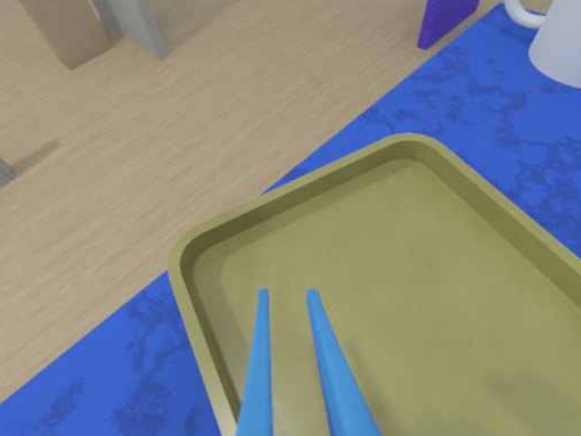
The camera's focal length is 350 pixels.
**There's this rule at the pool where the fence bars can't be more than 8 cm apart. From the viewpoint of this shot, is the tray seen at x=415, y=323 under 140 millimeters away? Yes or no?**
No.

